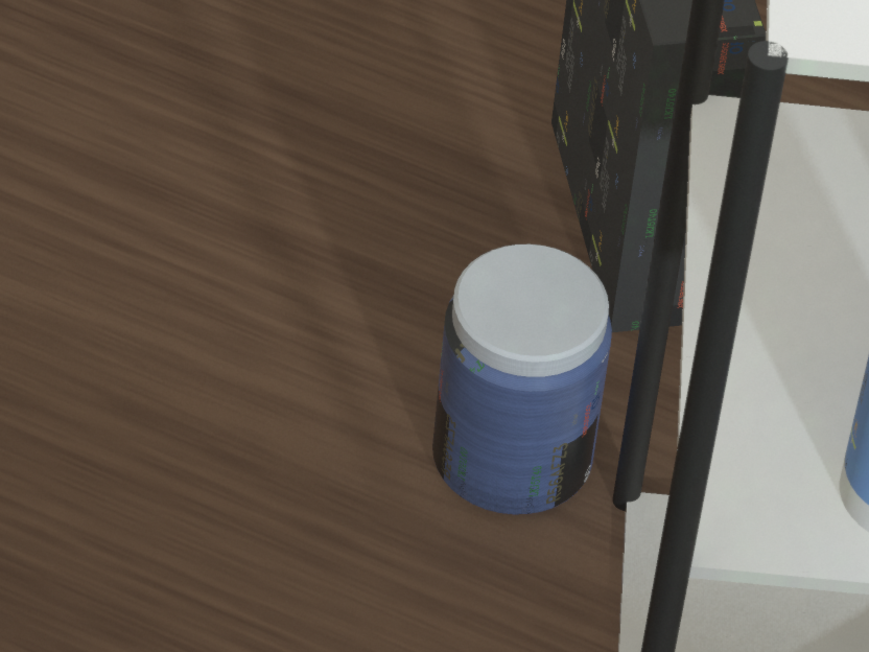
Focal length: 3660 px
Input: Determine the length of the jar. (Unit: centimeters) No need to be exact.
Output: 14
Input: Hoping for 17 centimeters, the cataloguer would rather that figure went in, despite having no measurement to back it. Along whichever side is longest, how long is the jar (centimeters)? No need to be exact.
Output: 14
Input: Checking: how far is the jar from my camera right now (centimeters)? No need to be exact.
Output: 173
